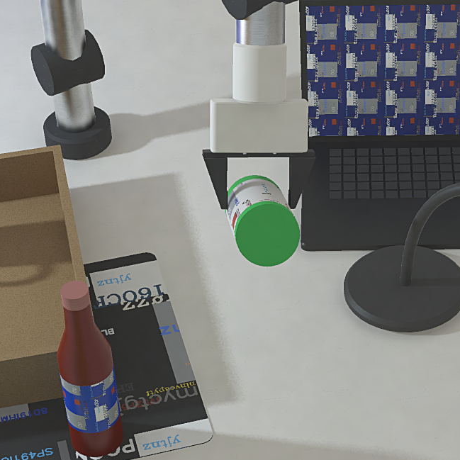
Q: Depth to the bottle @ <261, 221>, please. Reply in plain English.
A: The bottle @ <261, 221> is at a depth of 1.85 m.
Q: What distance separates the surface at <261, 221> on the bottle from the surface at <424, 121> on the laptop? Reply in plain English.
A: The 3D distance between the surface at <261, 221> on the bottle and the surface at <424, 121> on the laptop comes to 0.61 m.
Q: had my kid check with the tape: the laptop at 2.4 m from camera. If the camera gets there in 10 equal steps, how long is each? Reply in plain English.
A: That comes to 0.24 m.
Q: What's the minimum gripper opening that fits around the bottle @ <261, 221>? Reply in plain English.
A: The bottle @ <261, 221> has a width of 0.07 m.
